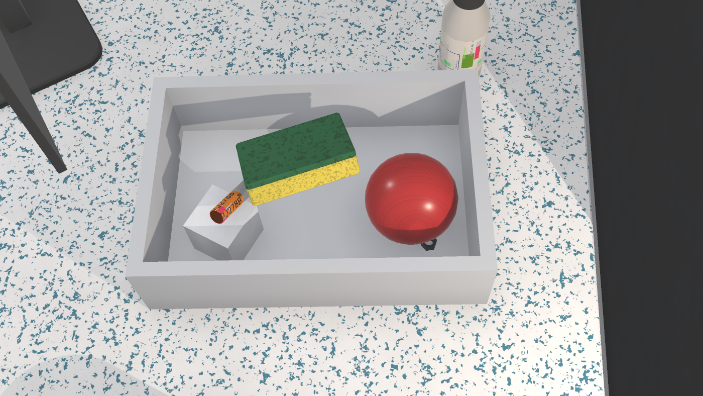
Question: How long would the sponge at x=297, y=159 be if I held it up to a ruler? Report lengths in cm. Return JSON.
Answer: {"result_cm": 9.6}

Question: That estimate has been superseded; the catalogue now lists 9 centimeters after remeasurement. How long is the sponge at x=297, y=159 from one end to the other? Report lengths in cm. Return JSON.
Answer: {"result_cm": 9}

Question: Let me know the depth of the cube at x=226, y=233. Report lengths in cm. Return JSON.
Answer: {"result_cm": 63.7}

